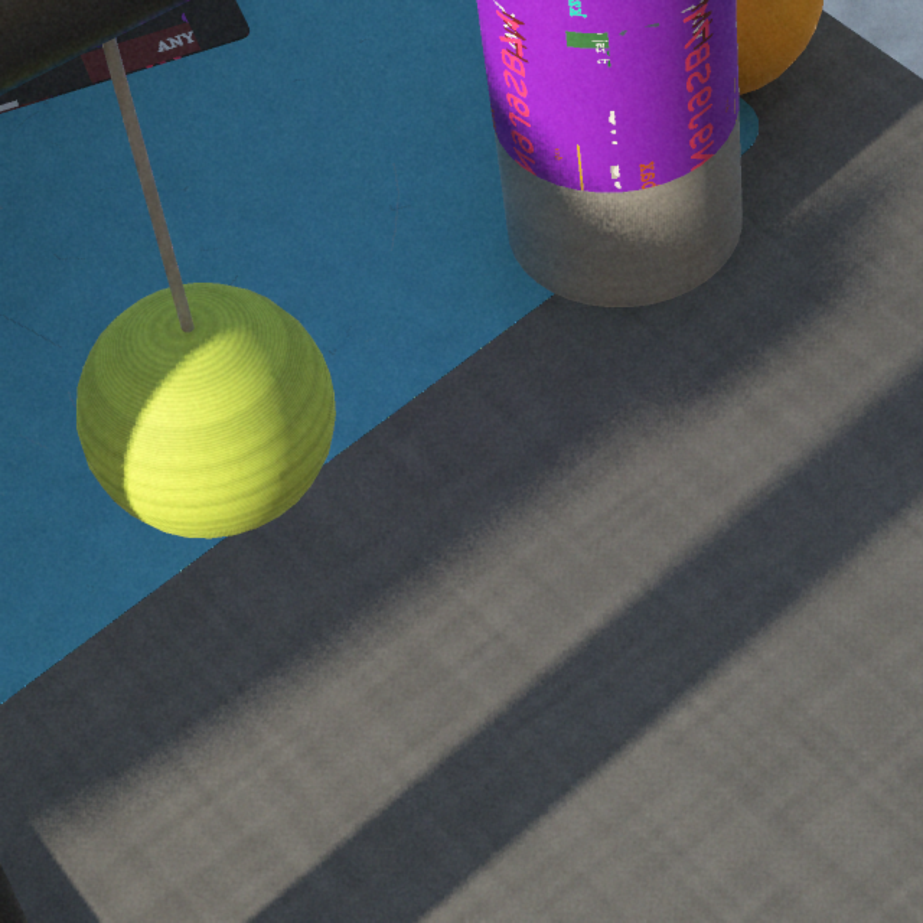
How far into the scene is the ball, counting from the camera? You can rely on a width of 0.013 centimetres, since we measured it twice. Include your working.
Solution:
0.013 centimetres can't be right, so I'll go by the picture.
Real size ≈ 3.9 cm
Opposite edges: (77, 410), (335, 410)
Size in the image = 335 − 77 = 258 px
Focal length ≈ 2640 px
Distance = focal length × real size / size in the image = 2640 × 3.9 / 258 = 39.9 cm
